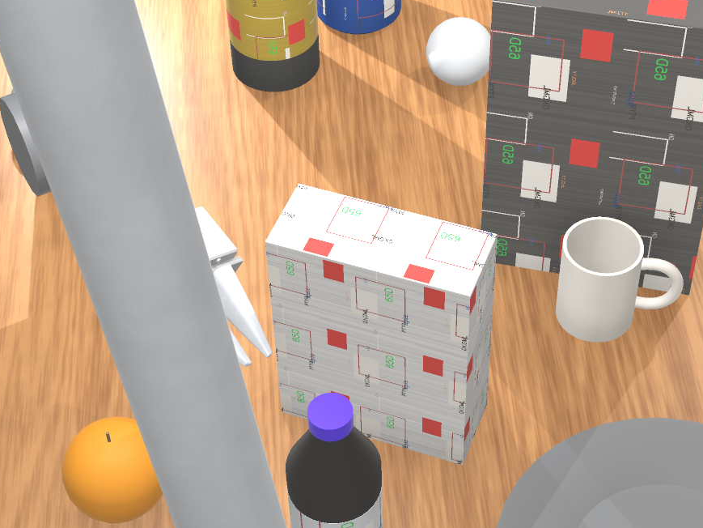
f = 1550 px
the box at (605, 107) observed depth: 120.8 centimeters
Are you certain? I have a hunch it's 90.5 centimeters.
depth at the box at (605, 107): 120.8 centimeters
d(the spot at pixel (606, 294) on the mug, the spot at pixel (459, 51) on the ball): 33.5 centimeters
